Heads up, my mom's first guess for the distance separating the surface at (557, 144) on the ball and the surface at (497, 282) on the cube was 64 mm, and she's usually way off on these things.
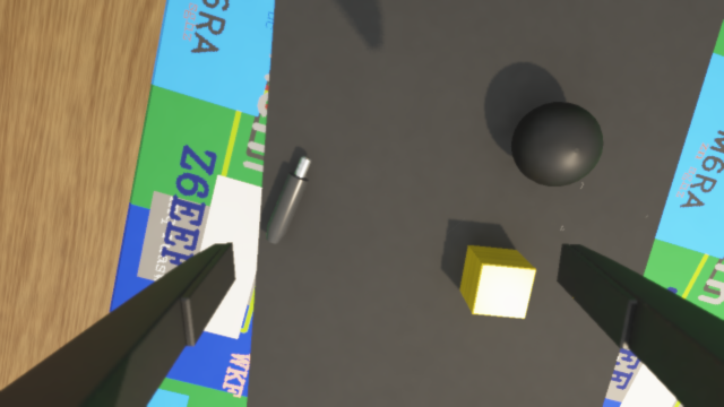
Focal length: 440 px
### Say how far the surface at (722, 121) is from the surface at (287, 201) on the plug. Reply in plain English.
I'd say 229 mm.

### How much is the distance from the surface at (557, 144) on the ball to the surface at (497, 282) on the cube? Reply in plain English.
Around 73 mm.

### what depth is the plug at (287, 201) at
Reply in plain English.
Around 221 mm.

